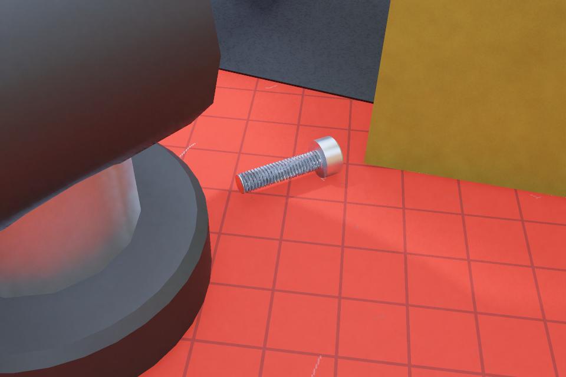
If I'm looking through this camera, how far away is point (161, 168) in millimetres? Close to 255 millimetres.
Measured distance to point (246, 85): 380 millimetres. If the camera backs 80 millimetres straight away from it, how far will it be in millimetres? It works out to 460 millimetres.
